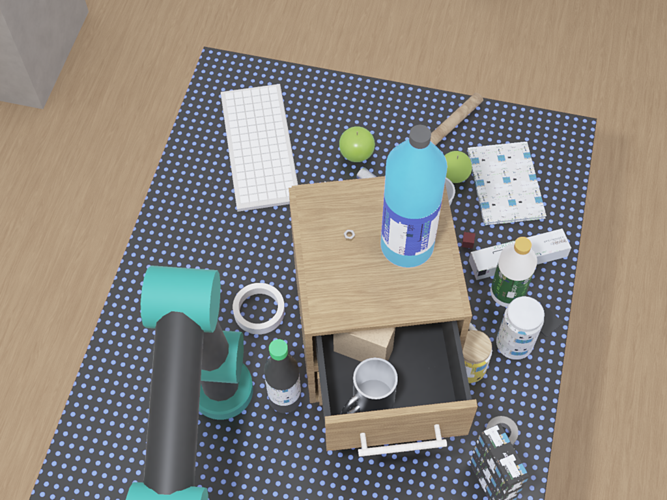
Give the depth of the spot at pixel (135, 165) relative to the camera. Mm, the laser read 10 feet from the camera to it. 10 feet
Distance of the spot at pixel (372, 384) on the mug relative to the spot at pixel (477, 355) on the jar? approx. 0.7 feet
